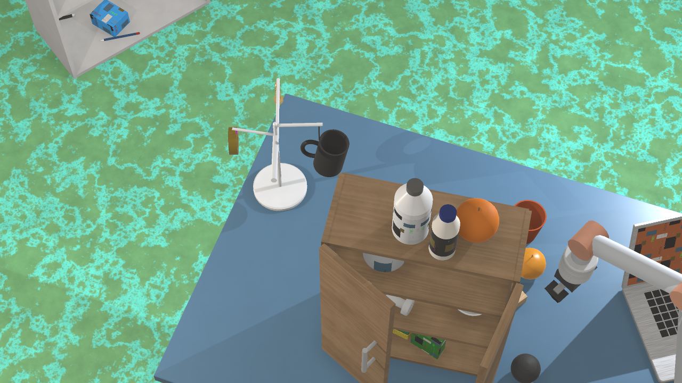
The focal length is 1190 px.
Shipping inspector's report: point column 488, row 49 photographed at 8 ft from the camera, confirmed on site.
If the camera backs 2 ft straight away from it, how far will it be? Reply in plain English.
It works out to 10 ft.

